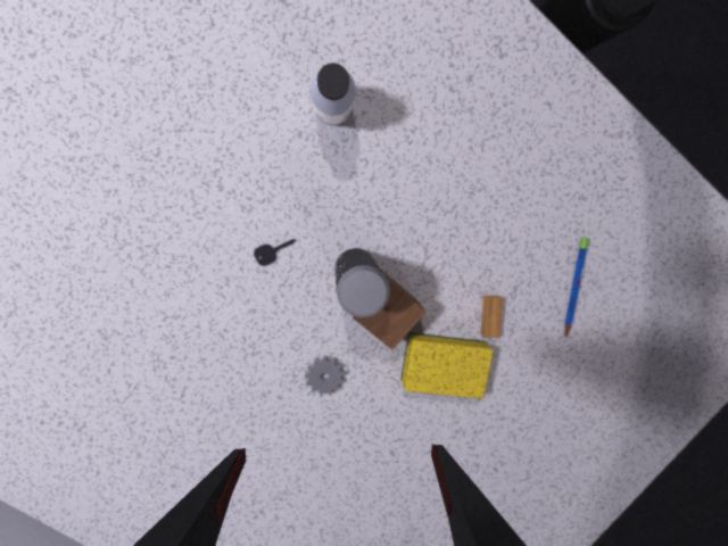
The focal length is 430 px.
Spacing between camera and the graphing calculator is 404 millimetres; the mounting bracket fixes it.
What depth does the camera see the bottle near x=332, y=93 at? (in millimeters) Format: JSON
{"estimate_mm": 395}
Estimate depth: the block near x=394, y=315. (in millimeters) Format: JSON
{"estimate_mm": 506}
